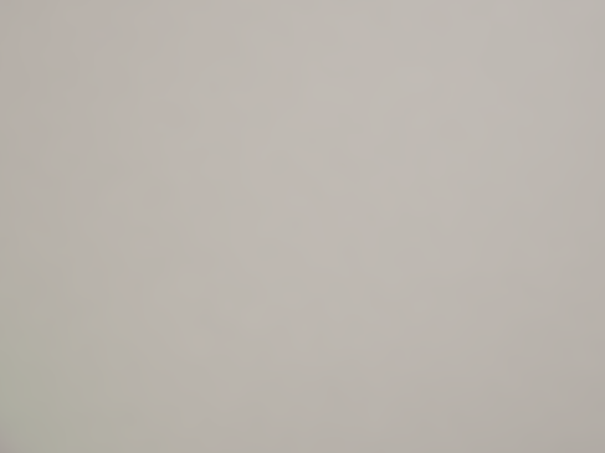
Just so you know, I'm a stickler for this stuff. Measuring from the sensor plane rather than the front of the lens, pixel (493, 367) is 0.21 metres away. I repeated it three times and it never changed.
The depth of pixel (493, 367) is 0.21 metres.
